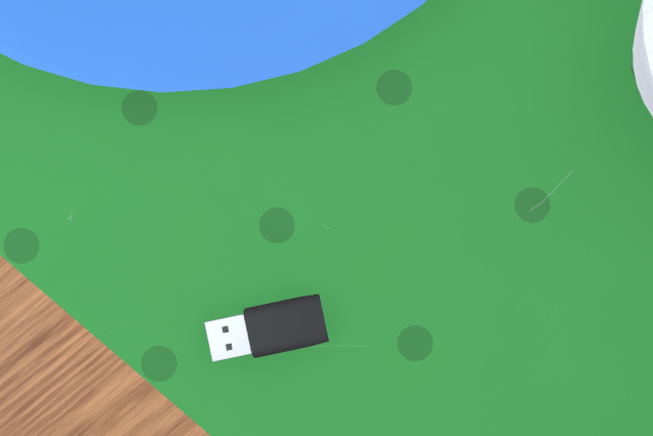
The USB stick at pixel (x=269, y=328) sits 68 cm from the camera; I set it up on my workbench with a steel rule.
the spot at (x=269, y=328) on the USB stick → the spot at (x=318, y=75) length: 8.7 cm
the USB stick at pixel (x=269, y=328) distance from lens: 68 cm
